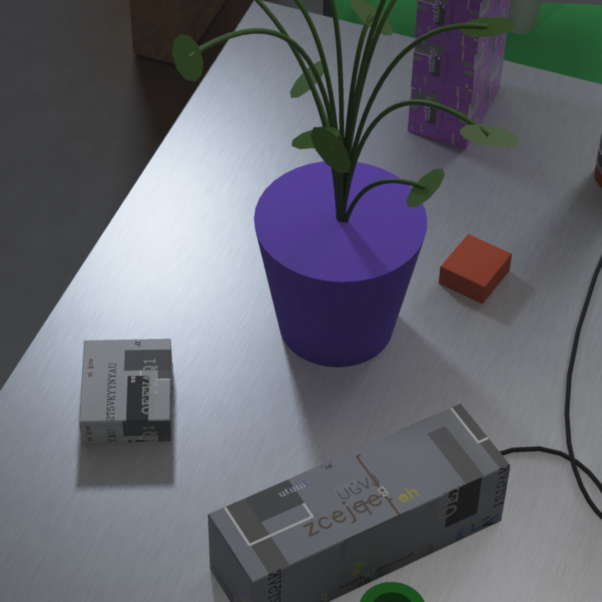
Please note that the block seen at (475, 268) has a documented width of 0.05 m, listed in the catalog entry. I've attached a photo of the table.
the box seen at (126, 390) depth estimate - 1.42 m.
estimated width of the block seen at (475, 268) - 0.05 m.
